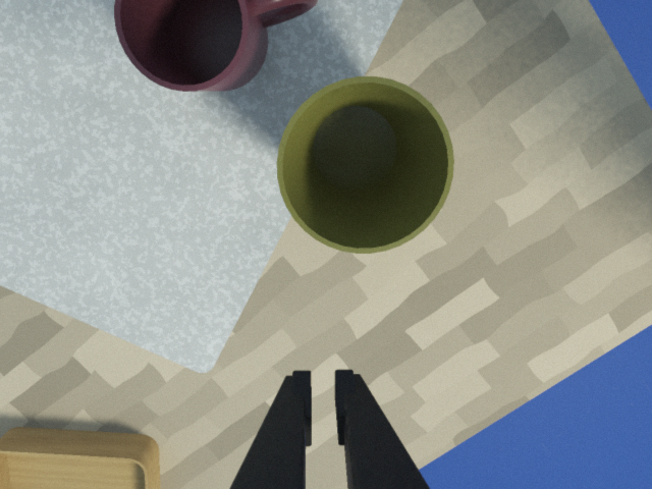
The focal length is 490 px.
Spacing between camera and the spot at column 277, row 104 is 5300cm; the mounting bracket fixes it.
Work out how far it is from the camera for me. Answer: That 5300cm doesn't fit this picture. I'd estimate 33.6cm.
